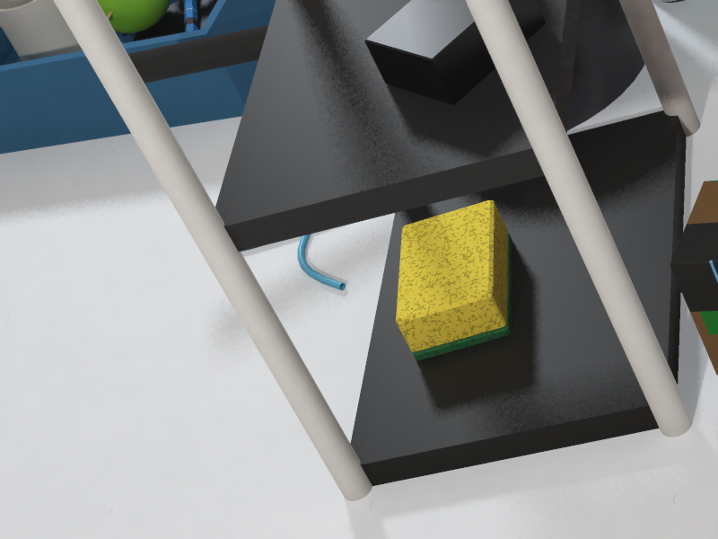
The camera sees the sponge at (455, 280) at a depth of 1261 mm.
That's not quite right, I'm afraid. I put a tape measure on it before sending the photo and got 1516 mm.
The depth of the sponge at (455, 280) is 1516 mm.
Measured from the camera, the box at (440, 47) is 1334 mm away.
